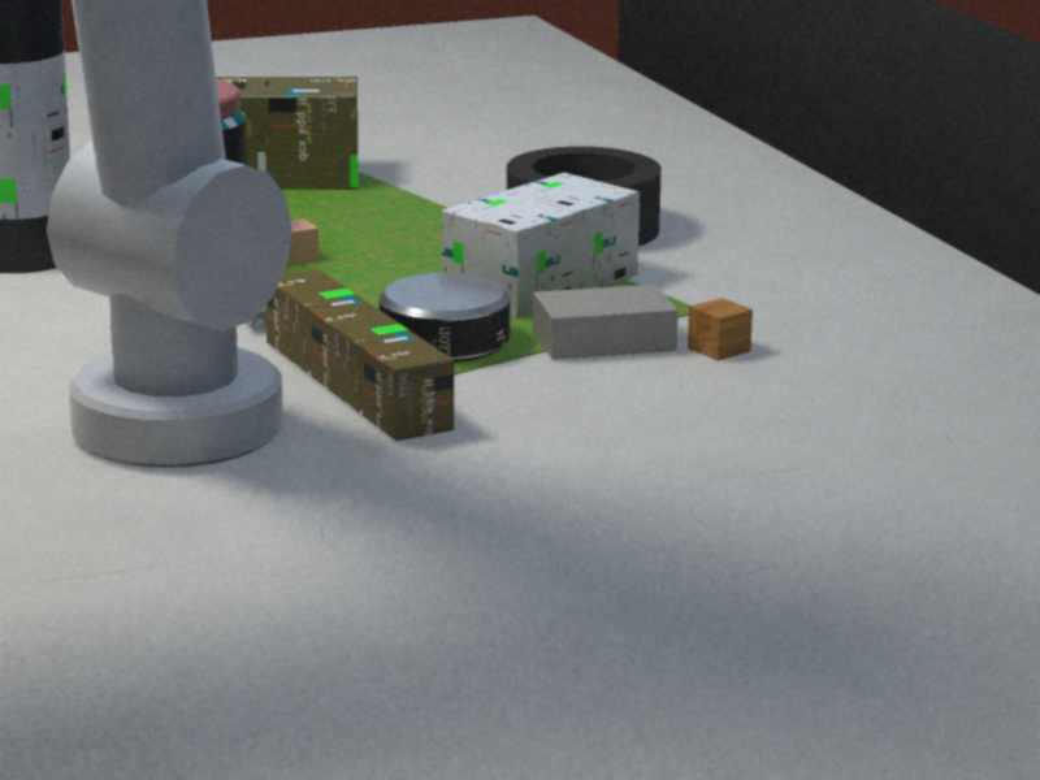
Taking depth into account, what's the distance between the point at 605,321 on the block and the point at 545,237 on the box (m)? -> 0.1 m.
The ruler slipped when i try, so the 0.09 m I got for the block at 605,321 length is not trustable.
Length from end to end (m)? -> 0.1 m.
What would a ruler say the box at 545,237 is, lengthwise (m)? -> 0.14 m.
